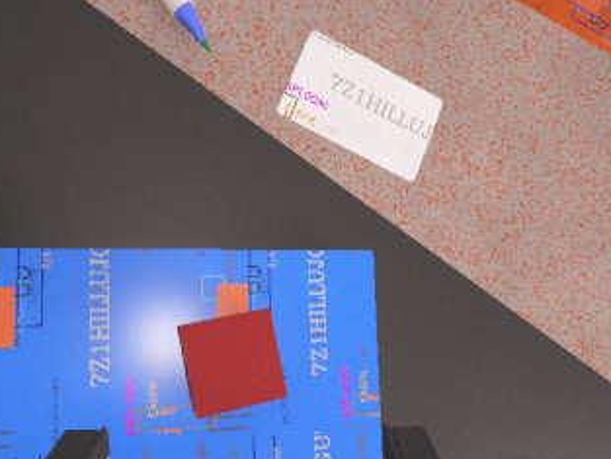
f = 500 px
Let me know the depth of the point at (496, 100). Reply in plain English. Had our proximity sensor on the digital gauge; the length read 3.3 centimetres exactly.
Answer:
I'd estimate 31.8 centimetres.
